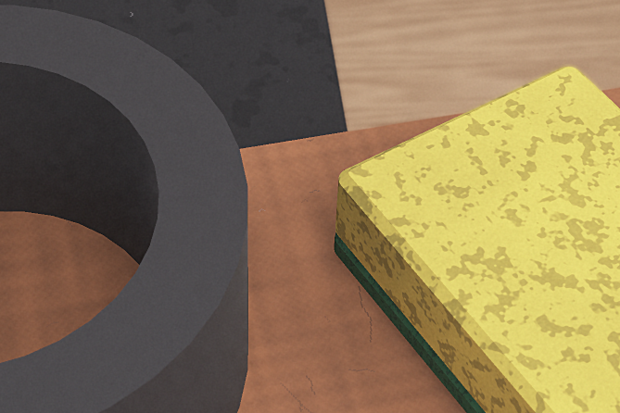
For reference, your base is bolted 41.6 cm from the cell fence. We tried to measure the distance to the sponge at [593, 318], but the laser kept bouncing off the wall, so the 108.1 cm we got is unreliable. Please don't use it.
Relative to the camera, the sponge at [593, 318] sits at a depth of 30.5 cm.
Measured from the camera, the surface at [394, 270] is 32.2 cm away.
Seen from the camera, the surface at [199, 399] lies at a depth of 28.9 cm.
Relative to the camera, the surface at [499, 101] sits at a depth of 34.1 cm.
